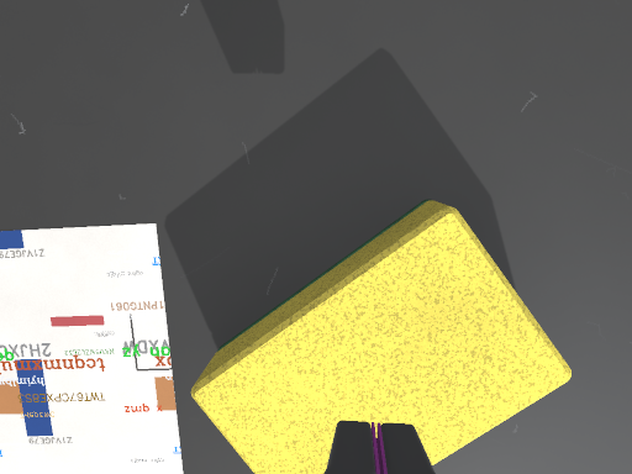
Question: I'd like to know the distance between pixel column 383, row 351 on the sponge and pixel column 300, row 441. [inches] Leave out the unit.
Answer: 1.7

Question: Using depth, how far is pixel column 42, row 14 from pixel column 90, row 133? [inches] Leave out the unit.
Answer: 2

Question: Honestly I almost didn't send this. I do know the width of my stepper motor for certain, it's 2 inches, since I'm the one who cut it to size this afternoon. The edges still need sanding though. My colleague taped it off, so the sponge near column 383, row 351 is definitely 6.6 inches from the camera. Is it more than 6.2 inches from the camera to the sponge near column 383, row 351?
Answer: Yes

